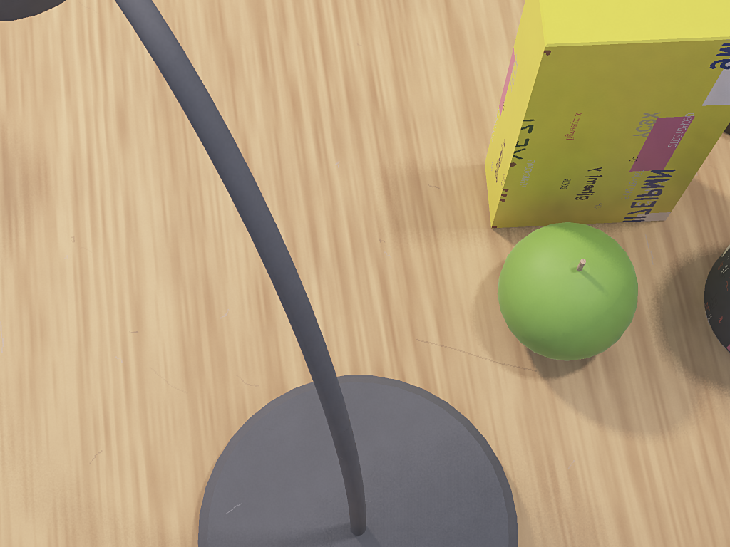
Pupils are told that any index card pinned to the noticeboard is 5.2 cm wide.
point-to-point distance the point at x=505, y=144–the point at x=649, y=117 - 7.3 cm
